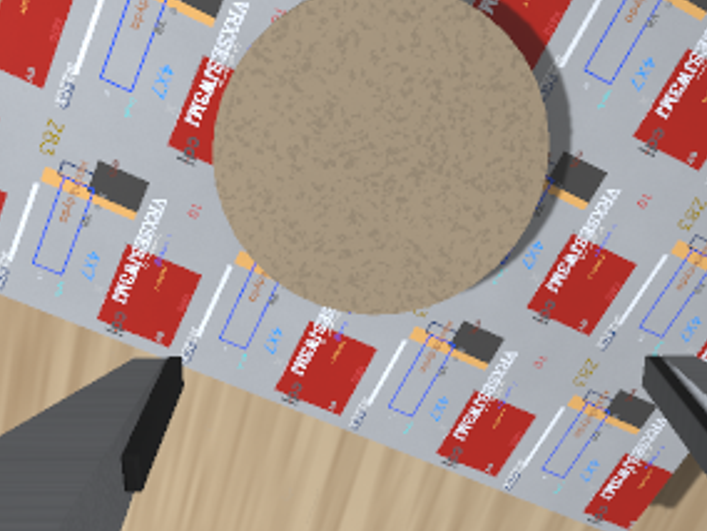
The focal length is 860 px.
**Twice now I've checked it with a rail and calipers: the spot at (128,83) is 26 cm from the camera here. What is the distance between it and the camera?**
26 cm.

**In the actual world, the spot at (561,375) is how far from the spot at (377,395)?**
6.6 cm.

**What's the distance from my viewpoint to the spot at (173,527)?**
33.7 cm.

